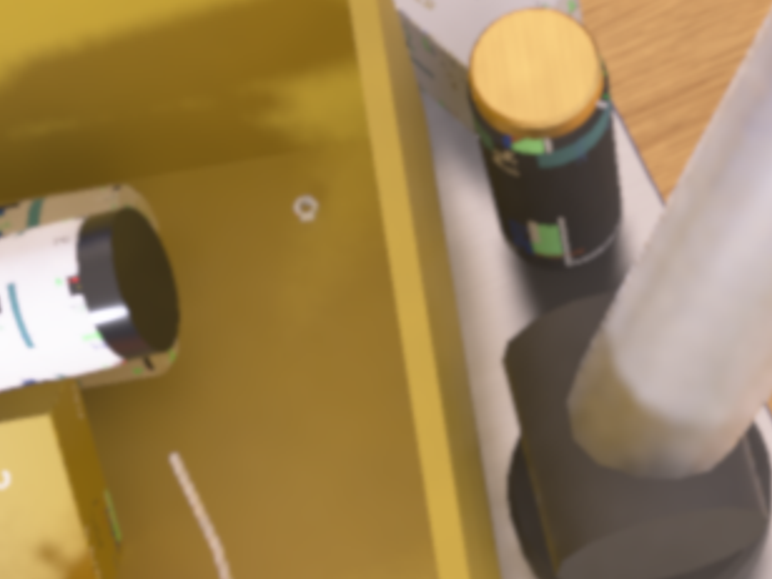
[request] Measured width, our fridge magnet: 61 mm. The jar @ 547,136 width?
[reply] Maybe 57 mm.
